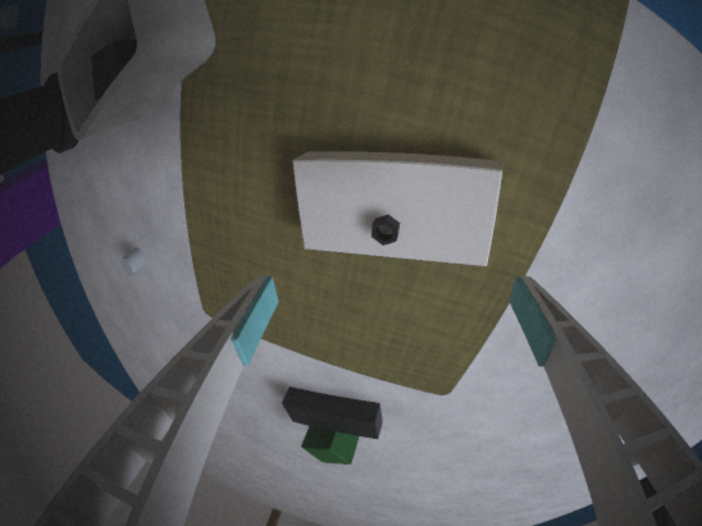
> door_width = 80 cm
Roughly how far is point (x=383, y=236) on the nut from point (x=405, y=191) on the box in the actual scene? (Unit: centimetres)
about 2.6 cm
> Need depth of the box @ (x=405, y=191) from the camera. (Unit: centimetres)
about 14.2 cm
